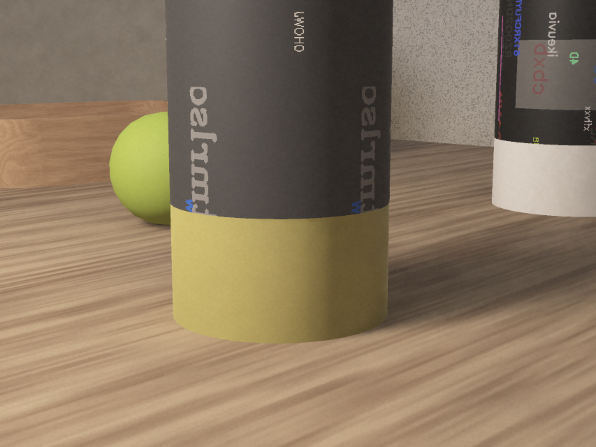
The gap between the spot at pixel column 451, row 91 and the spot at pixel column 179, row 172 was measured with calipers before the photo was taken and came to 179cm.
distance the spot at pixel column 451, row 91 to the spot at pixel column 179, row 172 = 179cm
